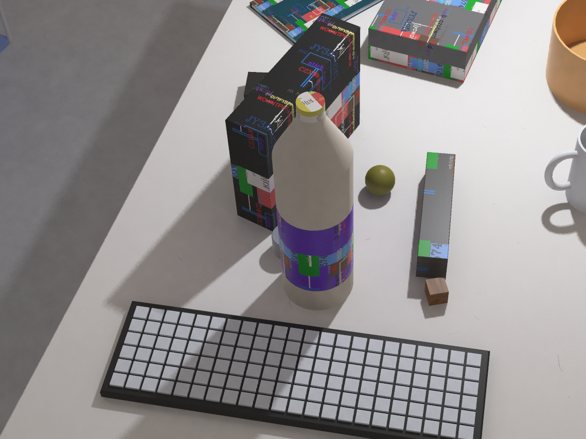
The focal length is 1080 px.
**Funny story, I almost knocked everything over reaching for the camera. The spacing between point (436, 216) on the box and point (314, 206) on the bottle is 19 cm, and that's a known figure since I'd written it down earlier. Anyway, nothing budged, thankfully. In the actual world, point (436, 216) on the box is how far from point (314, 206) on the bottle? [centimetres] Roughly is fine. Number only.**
19

